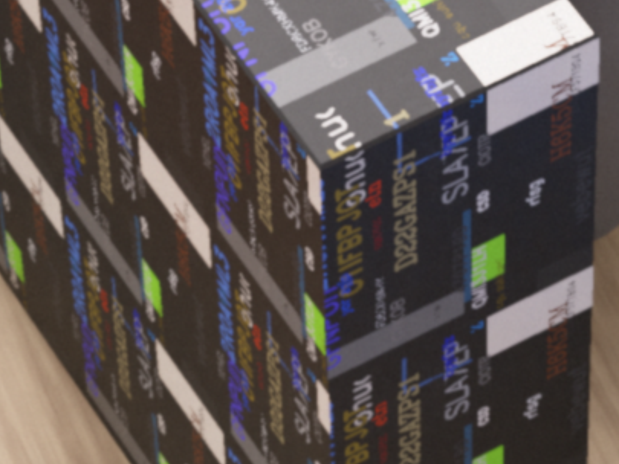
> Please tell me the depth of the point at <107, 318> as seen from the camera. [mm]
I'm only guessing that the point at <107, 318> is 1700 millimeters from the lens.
1130 millimeters
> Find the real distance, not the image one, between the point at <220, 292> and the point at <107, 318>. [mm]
91 millimeters
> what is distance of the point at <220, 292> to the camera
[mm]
1043 millimeters
